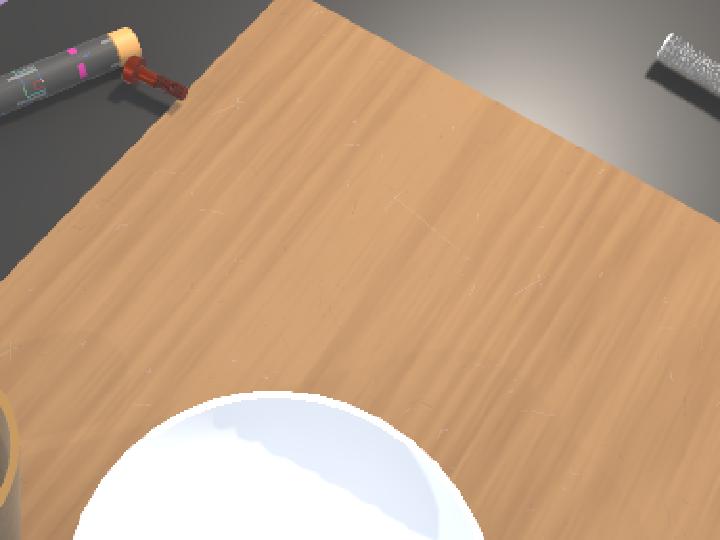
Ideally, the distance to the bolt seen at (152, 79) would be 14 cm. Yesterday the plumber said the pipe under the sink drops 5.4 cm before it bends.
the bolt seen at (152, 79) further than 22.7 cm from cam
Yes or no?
Yes

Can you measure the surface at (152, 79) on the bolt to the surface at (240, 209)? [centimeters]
~8.7 cm

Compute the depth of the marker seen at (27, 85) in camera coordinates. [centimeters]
~48.3 cm

